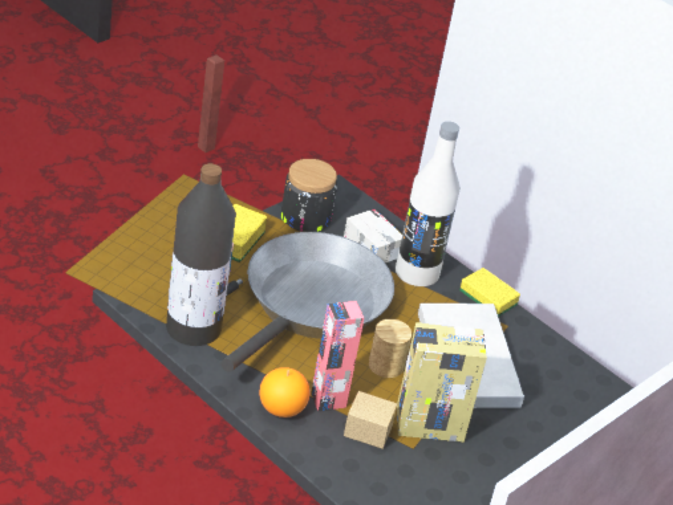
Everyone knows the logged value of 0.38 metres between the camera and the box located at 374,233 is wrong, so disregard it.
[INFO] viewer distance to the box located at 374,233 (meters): 2.66
